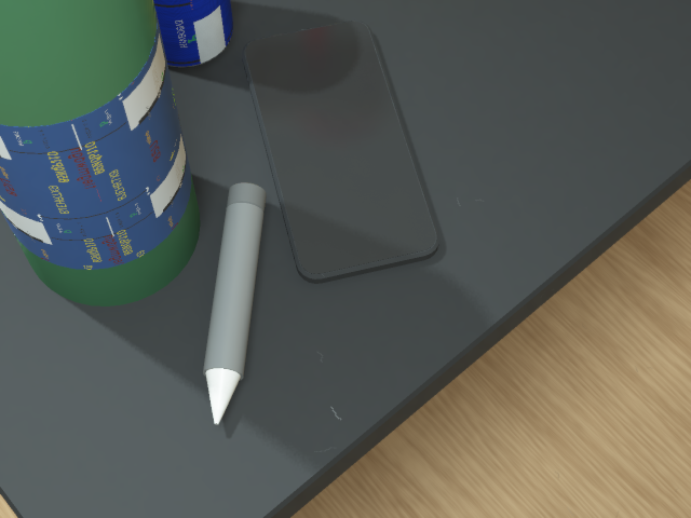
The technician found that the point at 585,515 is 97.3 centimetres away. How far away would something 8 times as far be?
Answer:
That would be 778.4 centimetres.
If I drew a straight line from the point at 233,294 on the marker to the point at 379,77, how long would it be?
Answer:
12.3 centimetres
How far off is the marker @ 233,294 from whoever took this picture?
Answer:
The camera is 42.9 centimetres from the marker @ 233,294.
